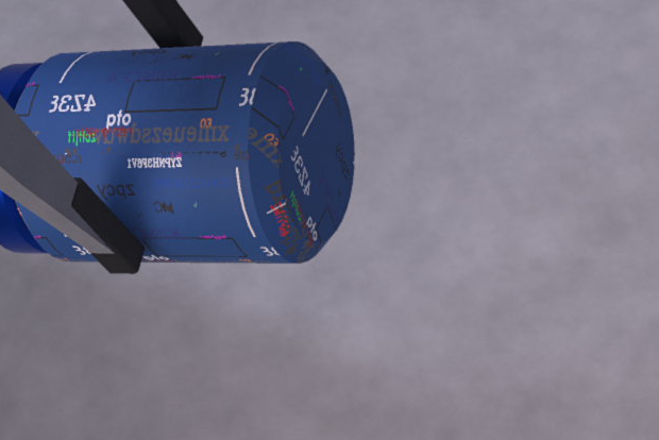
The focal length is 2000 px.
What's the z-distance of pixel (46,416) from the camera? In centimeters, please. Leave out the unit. 165
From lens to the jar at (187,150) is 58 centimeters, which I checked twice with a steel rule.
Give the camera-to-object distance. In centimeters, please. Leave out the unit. 58
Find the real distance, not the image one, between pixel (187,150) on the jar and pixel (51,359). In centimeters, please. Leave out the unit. 119.9
